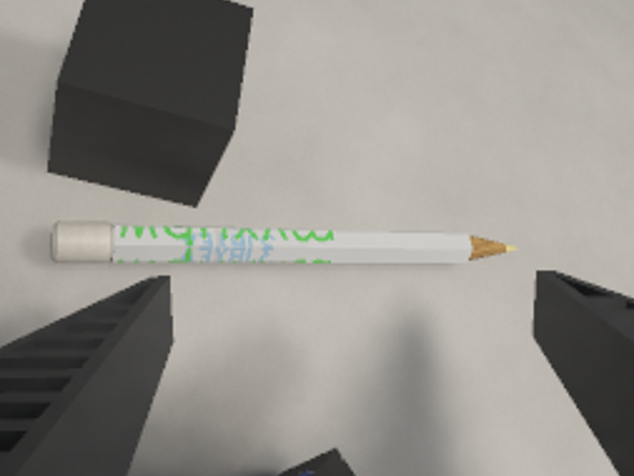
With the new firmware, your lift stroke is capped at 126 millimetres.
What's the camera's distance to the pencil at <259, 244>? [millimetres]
Approximately 186 millimetres.
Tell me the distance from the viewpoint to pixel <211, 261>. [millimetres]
Approximately 184 millimetres.
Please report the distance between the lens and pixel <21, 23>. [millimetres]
Approximately 199 millimetres.
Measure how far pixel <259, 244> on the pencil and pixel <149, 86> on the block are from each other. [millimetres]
Approximately 52 millimetres.
